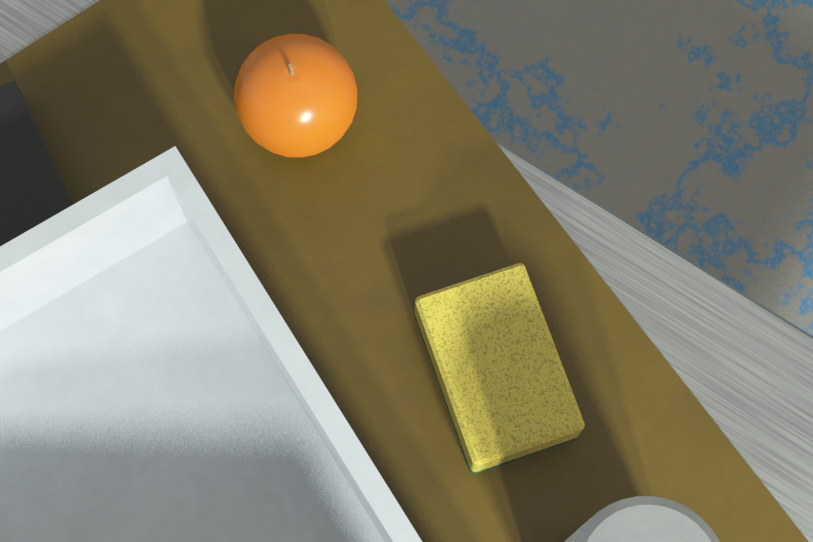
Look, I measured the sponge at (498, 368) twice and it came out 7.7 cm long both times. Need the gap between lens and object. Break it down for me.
Real size = 7.7 cm (as stated)
Edge pixels: (467, 280), (529, 454)
Size in pixels = √((529 − 467)² + (454 − 280)²) = 185 px
Focal length ≈ 1520 px
Depth = focal length × real size / size in pixels = 1520 × 7.7 / 185 = 63.3 cm
